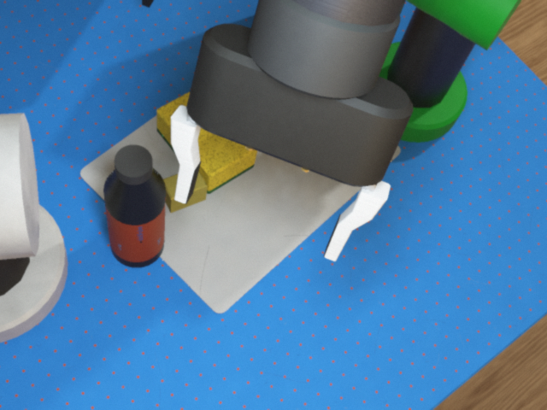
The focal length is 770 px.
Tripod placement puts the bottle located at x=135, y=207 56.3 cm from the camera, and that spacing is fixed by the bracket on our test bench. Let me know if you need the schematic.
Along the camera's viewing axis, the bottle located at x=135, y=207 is 56.3 cm out.
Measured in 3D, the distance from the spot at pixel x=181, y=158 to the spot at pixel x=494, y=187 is 42.6 cm.
